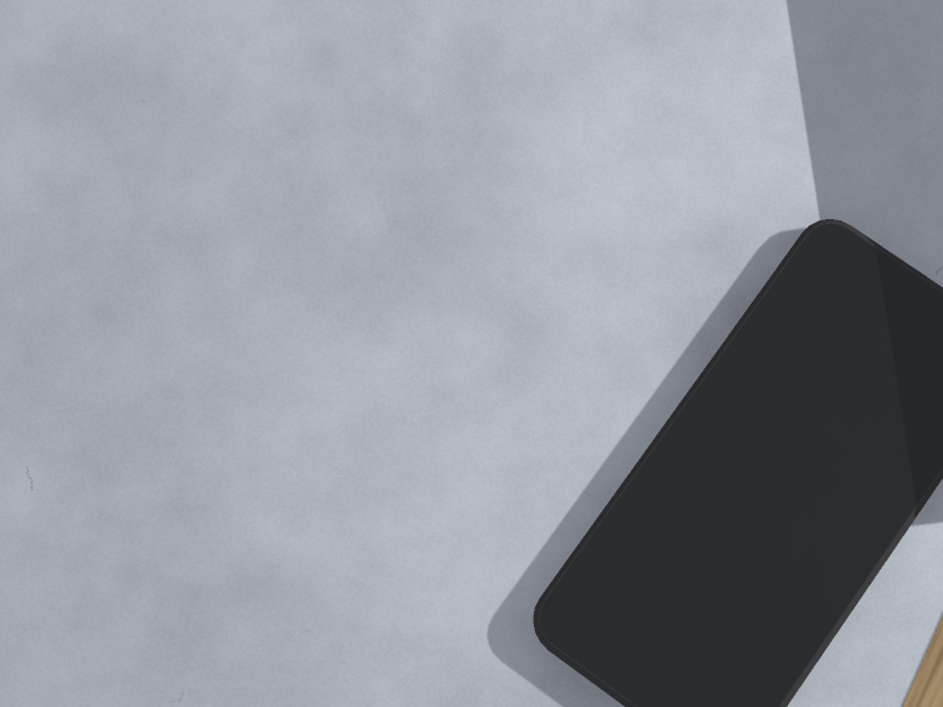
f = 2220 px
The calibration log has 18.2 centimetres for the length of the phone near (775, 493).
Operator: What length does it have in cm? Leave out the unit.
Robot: 18.2
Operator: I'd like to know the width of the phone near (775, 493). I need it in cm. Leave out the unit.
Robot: 8.8
